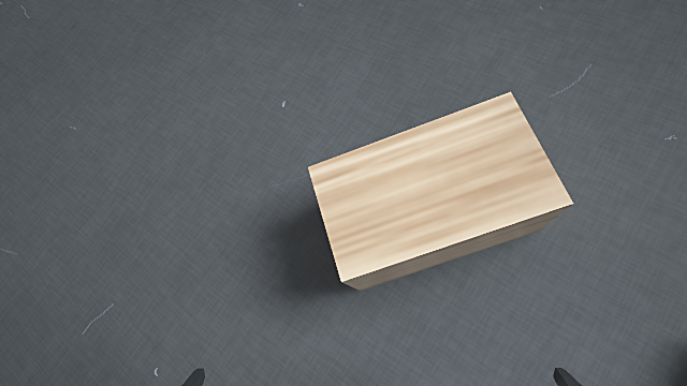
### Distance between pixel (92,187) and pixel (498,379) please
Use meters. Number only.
0.268

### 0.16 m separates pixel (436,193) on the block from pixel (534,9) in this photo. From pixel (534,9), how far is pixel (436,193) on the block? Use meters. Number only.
0.16

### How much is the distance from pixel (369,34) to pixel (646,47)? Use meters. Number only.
0.163

